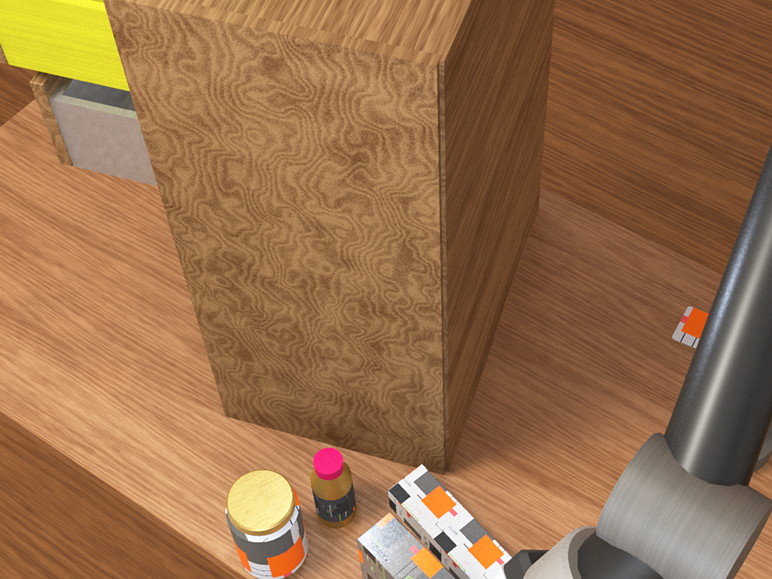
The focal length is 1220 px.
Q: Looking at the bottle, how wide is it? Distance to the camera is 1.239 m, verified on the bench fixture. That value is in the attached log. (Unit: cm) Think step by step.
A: Distance = 123.9 cm (as stated)
Opposite edges: (312, 492), (352, 484)
Apparent span = √((352 - 312)² + (492 - 484)²) = 41 px
Actual span = distance × apparent span / focal length = 123.9 × 41 / 1220 = 4.2 cm
